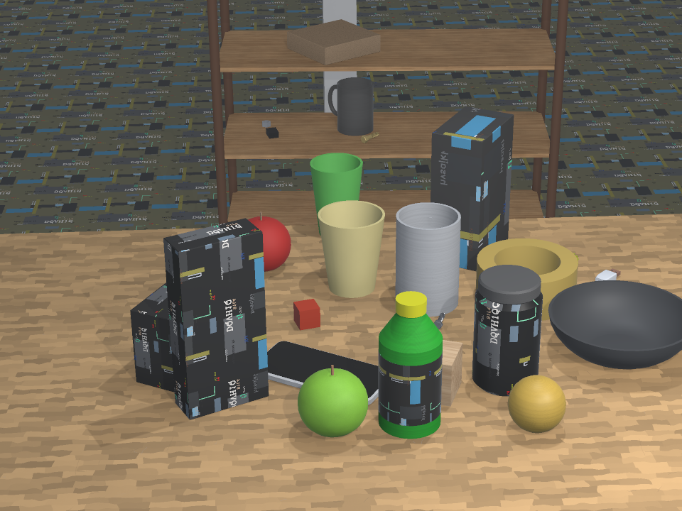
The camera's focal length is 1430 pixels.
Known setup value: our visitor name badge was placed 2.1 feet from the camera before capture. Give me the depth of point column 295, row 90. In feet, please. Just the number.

15.7

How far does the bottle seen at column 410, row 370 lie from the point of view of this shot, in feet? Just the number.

4.5

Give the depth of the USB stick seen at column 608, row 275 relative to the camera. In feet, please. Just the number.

5.5

